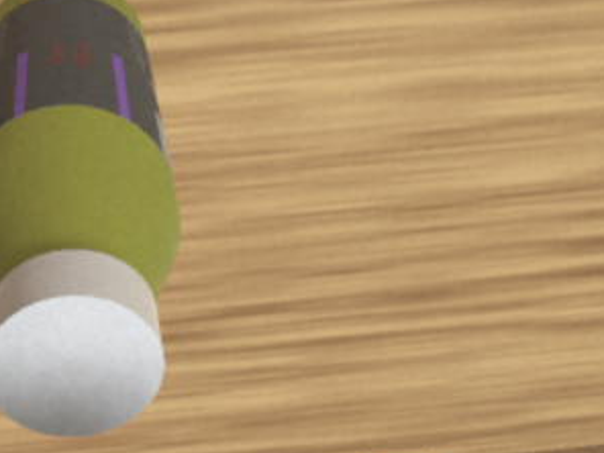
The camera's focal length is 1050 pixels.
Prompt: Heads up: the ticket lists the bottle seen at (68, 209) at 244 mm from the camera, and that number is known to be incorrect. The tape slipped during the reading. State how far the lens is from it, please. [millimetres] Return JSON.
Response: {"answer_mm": 181}

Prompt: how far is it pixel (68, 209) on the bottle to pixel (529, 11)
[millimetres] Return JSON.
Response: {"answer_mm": 170}

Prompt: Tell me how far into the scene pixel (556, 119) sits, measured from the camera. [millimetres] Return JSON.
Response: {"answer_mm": 324}

